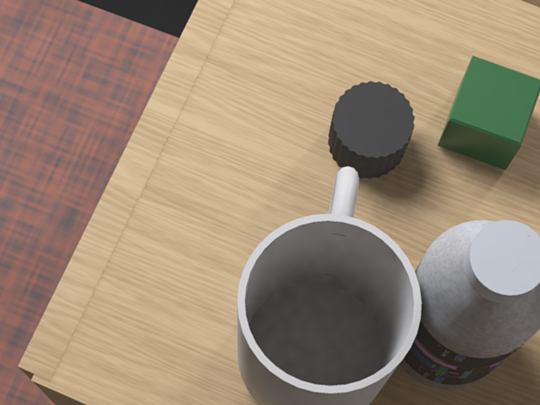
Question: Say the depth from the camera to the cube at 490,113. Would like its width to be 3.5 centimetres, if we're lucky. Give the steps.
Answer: Actual size: about 3.8 cm
Edges: (454, 100), (527, 126)
Apparent size = sqrt((527 - 454)^2 + (126 - 100)^2) = 77 px
Focal length: about 1190 px
Depth = focal length * actual size / apparent size = 1190 * 3.8 / 77 = 58.7 cm
